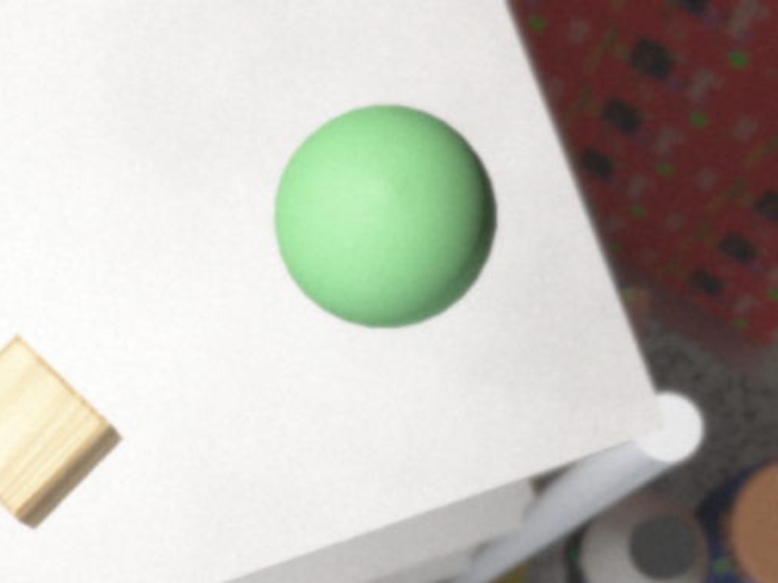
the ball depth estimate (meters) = 0.35
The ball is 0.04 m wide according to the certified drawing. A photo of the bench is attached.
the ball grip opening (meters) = 0.04
